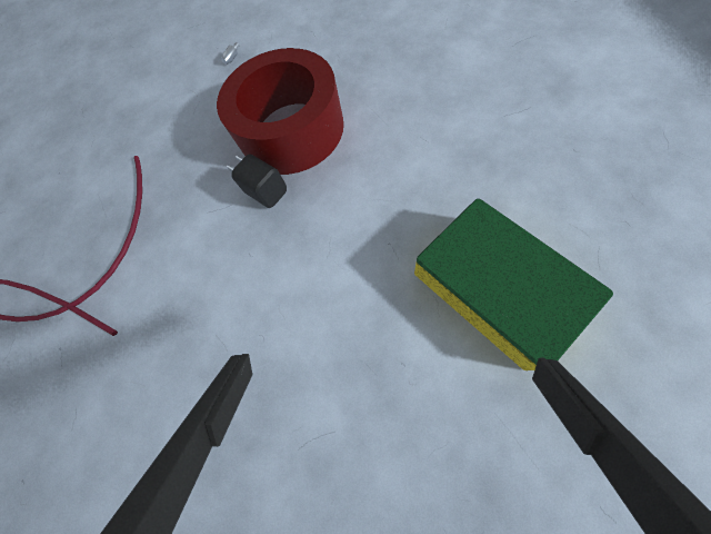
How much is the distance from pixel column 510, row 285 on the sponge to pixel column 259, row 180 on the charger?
Approximately 0.216 m.
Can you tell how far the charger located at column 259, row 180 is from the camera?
That's 0.257 m.
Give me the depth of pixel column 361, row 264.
Depth: 0.256 m.
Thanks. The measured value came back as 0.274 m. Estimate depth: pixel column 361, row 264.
That's given as 0.274 m.
